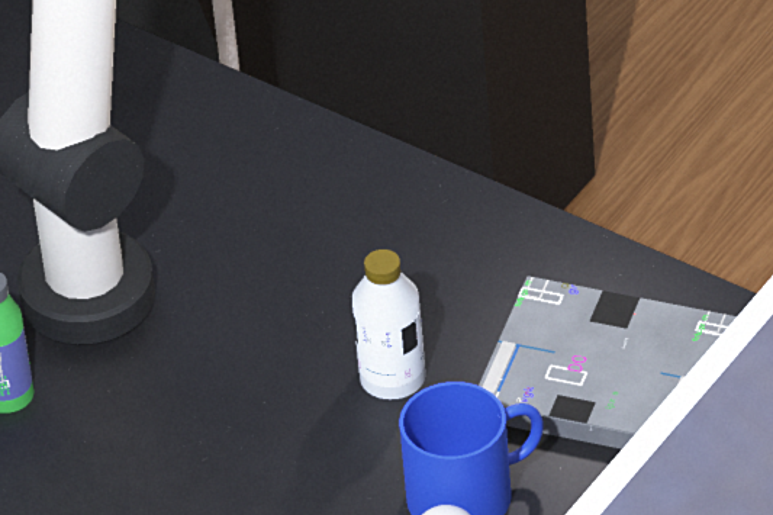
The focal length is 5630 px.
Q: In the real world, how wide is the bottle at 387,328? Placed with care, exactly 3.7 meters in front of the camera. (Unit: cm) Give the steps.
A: Distance = 370.0 cm (as stated)
Endpoints: (356, 327), (419, 321)
Apparent size = √((419 − 356)² + (327 − 321)²) = 63 px
Physical size = distance × apparent size / focal length = 370.0 × 63 / 5630 = 4.1 cm
